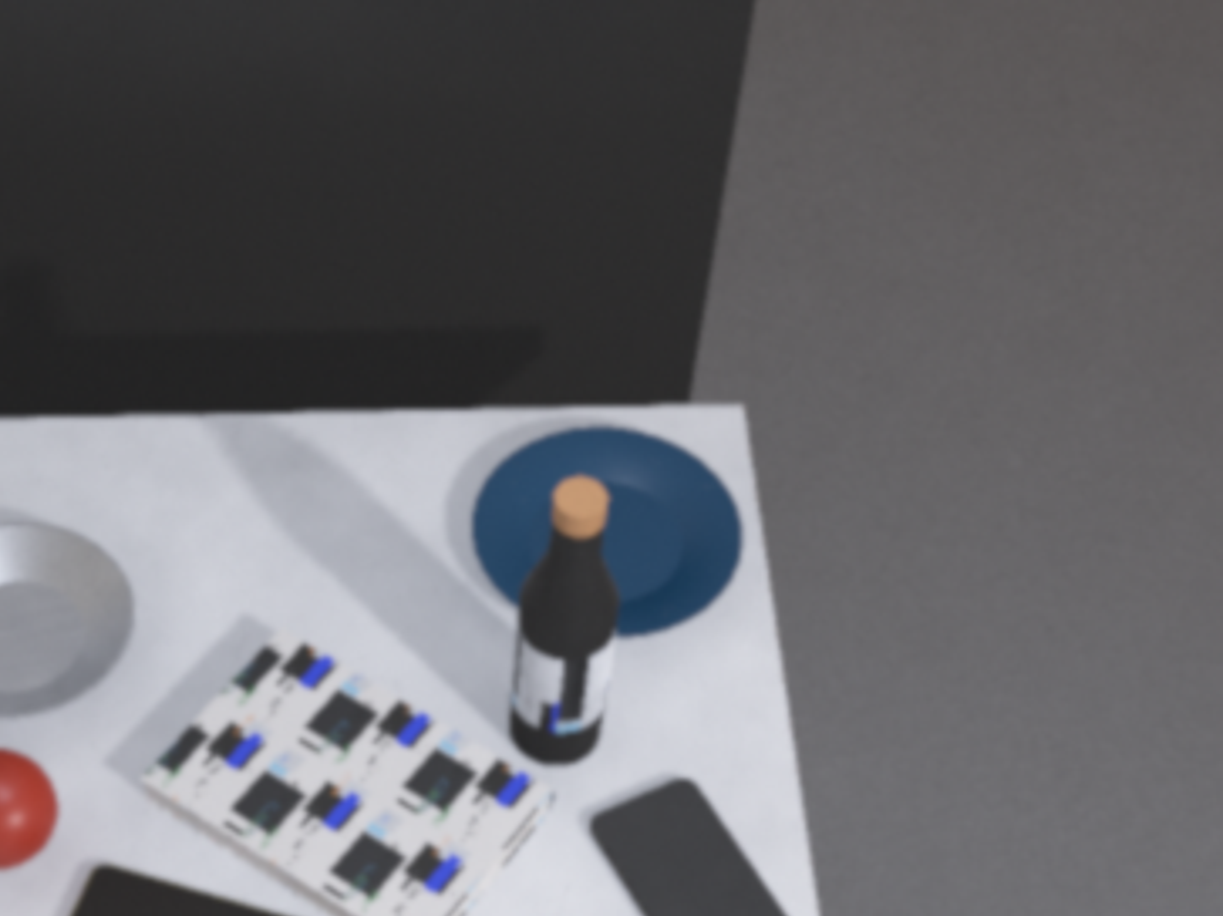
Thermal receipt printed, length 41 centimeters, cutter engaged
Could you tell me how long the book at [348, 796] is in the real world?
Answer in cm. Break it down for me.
Depth: about 146.7 cm
Edges: (208, 704), (490, 883)
Apparent size = sqrt((490 - 208)^2 + (883 - 704)^2) = 334 px
Focal length: about 2350 px
Actual size = depth * apparent size / focal length = 146.7 * 334 / 2350 = 20.9 cm
